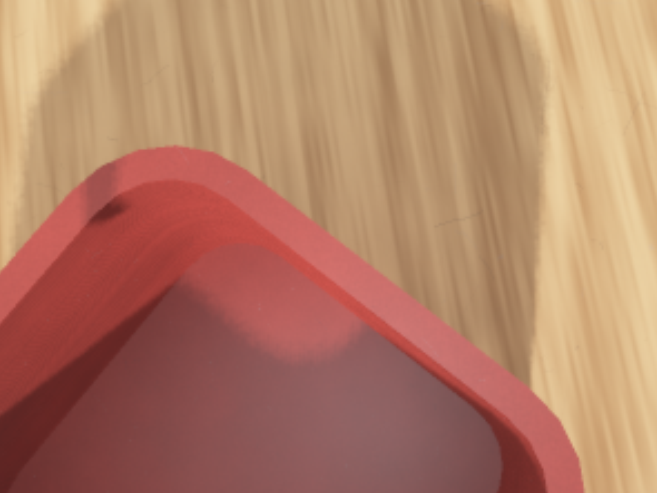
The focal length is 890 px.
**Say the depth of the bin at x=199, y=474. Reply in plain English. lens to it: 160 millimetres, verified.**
160 millimetres.

